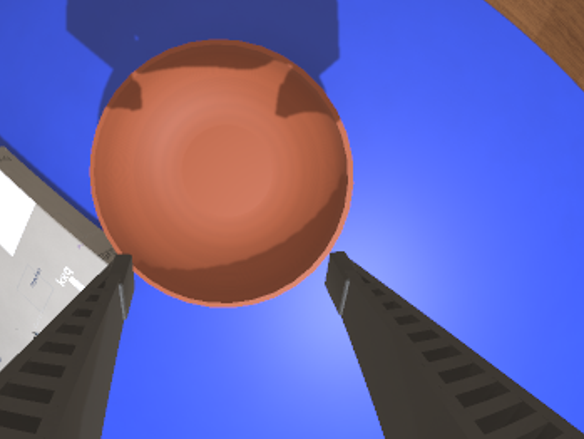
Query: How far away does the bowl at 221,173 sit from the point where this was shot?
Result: About 24cm.
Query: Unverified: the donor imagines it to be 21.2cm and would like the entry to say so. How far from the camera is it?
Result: Depth: 24cm.
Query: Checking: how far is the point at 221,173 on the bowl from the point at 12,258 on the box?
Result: About 17.1cm.
